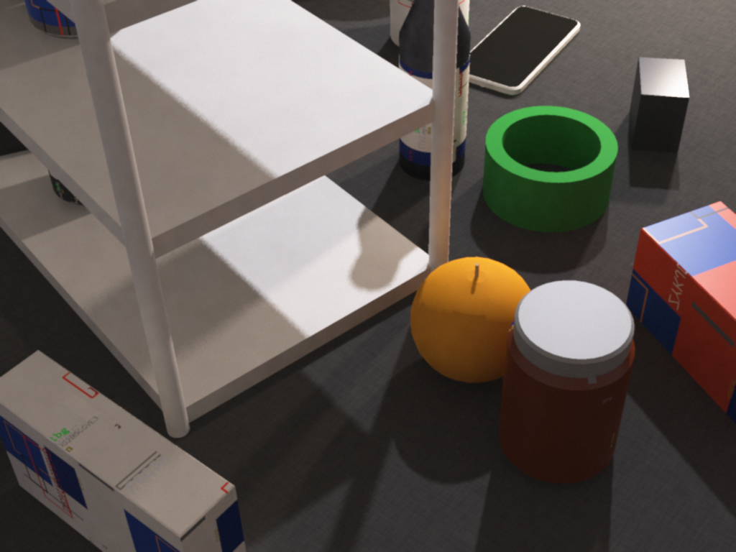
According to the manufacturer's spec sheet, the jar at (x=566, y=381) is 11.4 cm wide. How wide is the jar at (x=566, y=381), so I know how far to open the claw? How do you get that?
Physical size = 11.4 cm (from the question)
Answer: 11.4 cm
